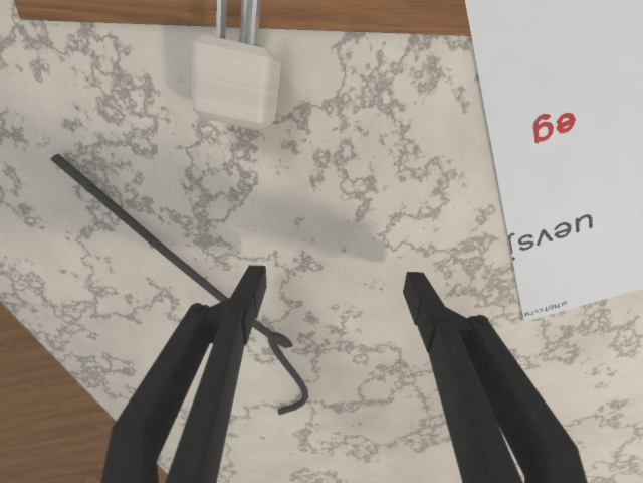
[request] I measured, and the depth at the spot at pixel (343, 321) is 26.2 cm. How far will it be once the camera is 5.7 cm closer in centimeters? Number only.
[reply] 20.5
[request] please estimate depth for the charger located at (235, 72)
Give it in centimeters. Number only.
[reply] 14.5
